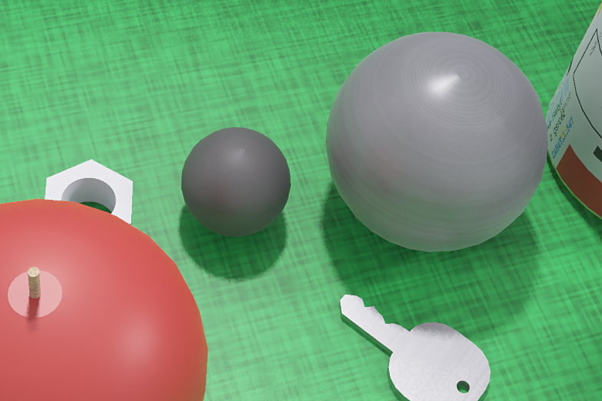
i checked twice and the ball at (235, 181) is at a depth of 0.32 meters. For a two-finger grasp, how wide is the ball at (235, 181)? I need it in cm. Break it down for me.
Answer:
Distance = 32.0 cm, as given
Edge pixels: (181, 181), (290, 181)
Size in the image = 290 − 181 = 109 px
Focal length ≈ 1230 px
Actual size = distance × size in the image ÷ focal length = 32.0 × 109 ÷ 1230 = 2.8 cm
